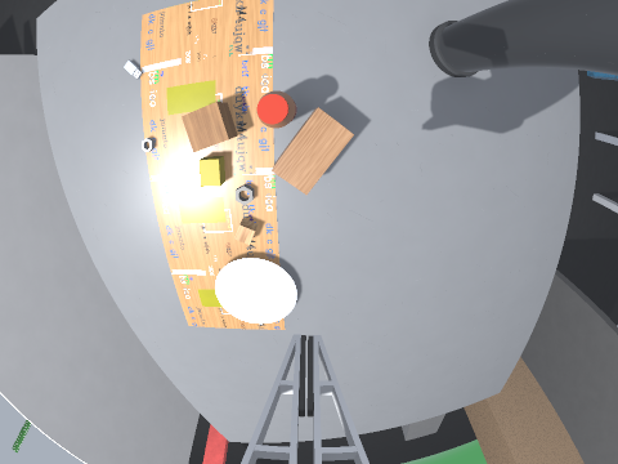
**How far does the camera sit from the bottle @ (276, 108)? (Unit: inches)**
~9.4 inches

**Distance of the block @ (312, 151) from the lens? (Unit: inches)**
~12.2 inches

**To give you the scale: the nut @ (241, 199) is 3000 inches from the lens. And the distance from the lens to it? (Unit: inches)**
I think there's been a mix-up: it looks like 15.3 inches, not 3000 inches.

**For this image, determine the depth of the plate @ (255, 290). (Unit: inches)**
~18.4 inches

